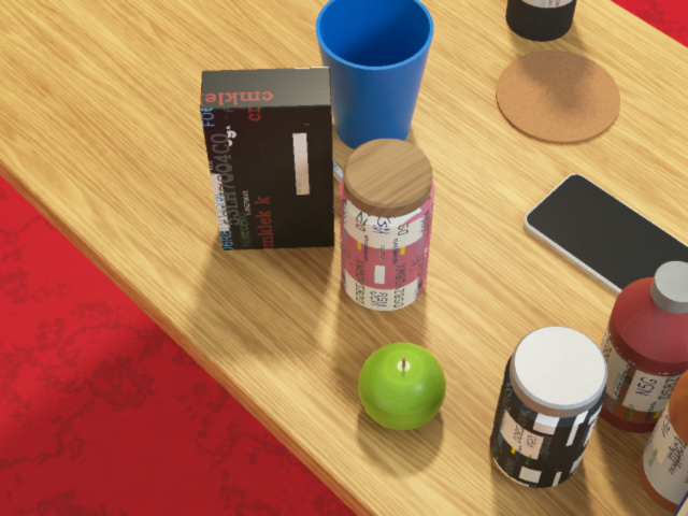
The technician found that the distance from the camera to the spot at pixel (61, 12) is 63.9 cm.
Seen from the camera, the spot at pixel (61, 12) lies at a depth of 63.9 cm.
